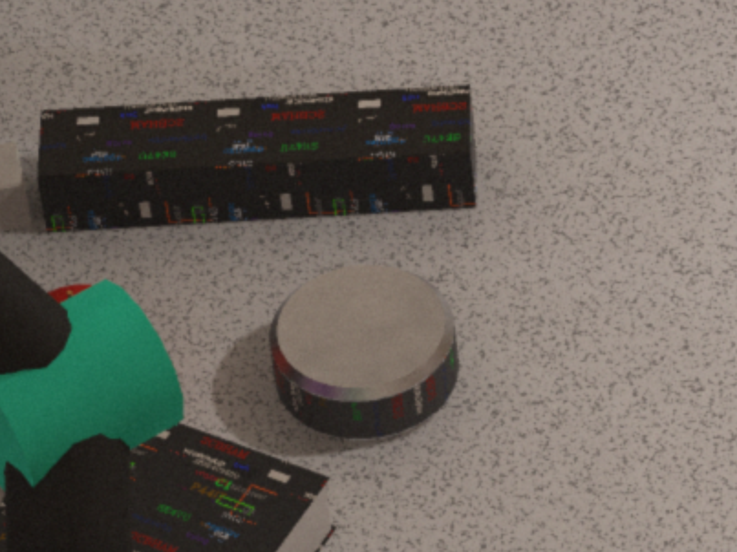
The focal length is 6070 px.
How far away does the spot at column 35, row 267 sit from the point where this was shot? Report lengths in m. 2.86 meters
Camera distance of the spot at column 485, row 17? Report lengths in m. 2.95 meters
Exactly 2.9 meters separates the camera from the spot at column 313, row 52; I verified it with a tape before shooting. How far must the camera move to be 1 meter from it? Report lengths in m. 1.9 meters
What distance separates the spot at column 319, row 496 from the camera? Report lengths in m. 2.66 meters
